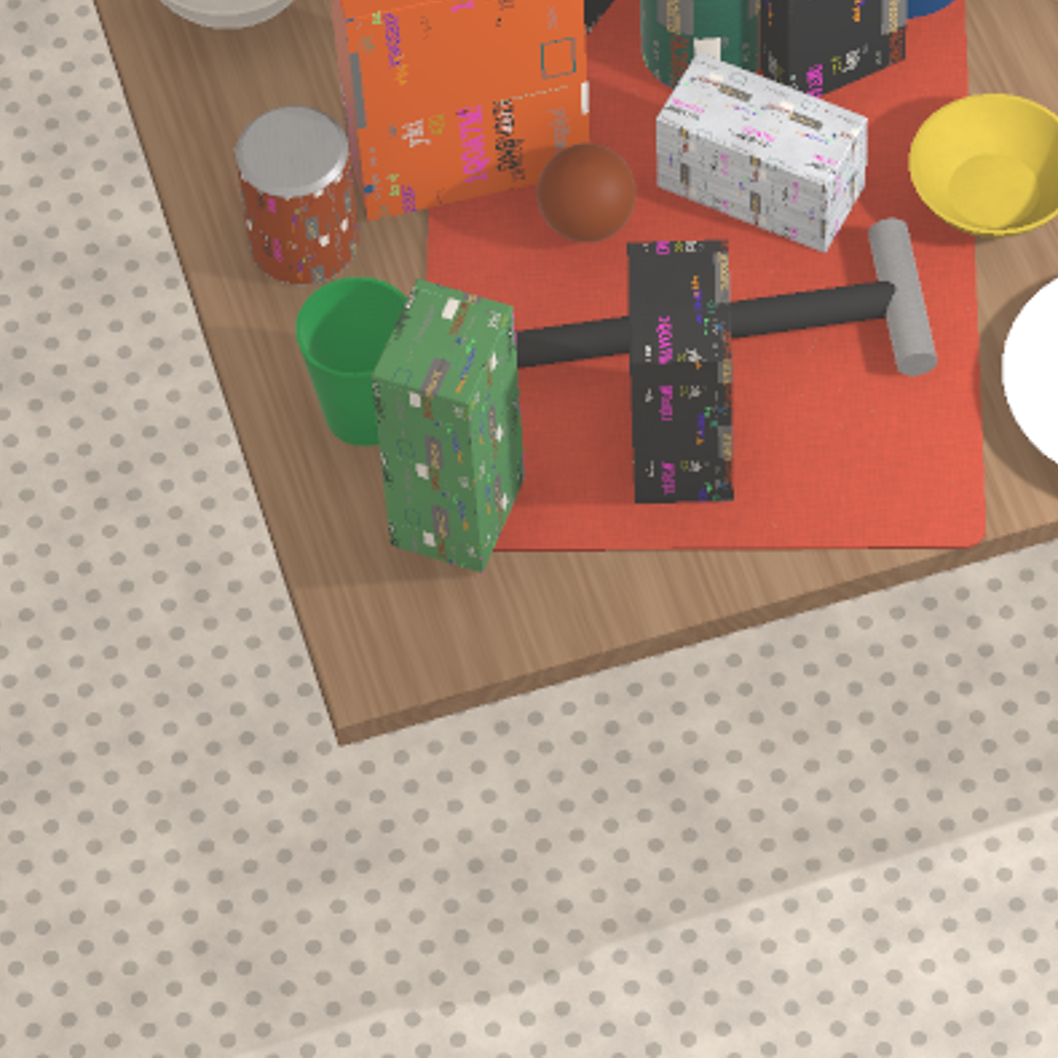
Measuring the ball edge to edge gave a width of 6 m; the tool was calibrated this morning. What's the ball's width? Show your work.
6 m can't be right, so I'll go by the picture.
Distance ≈ 333.5 cm
Opposite edges: (539, 194), (633, 194)
Size in pixels = 633 − 539 = 94 px
Focal length ≈ 5000 px
Real size = distance × size in pixels ÷ focal length = 333.5 × 94 ÷ 5000 = 6.3 cm
